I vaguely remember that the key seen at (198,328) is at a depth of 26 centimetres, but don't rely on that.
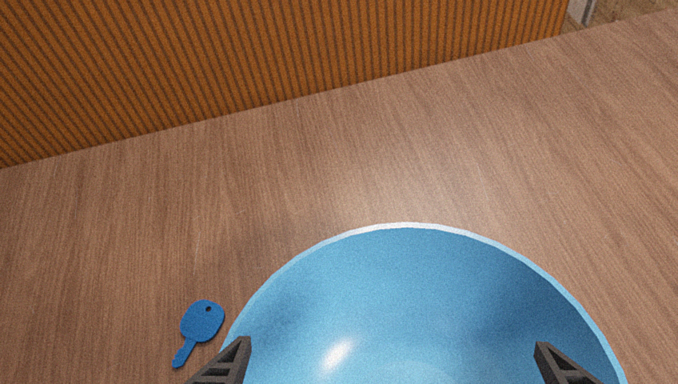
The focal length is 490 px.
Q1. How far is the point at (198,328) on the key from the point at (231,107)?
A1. about 46.3 centimetres

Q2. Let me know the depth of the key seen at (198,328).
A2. about 30.4 centimetres

